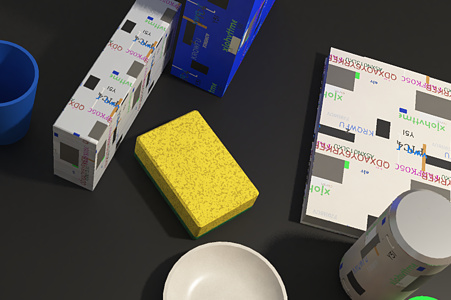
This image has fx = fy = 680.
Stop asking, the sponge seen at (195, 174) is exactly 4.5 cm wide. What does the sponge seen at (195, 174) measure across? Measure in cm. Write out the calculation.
Actual size ≈ 4.5 cm (from the question)
No estimate is needed, so the answer is 4.5 cm.
